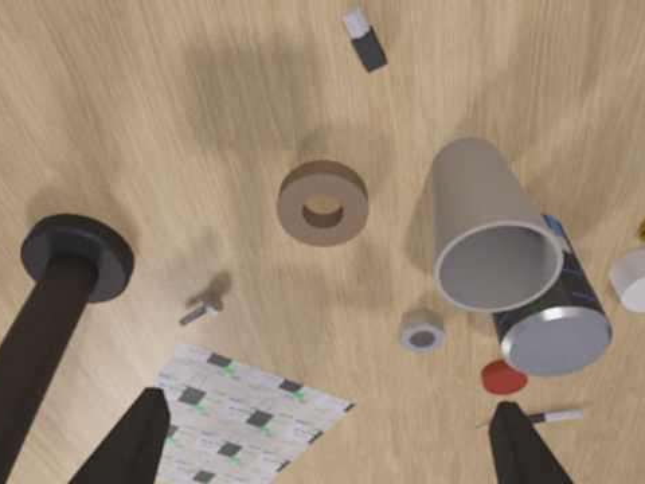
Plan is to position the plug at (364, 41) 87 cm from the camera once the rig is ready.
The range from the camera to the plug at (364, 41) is 34.3 cm.
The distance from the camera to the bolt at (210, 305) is 49.7 cm.
